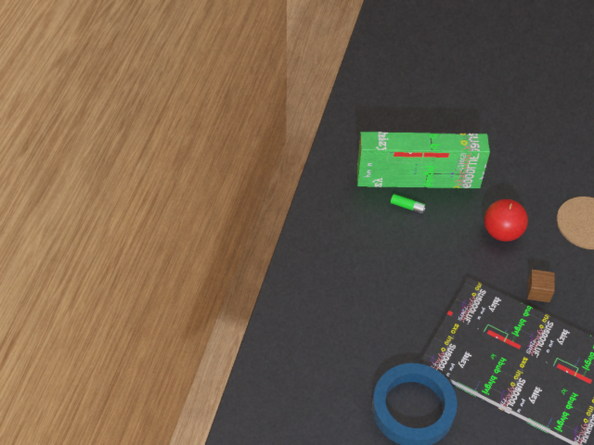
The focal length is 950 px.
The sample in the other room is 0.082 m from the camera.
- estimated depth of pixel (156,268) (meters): 1.6
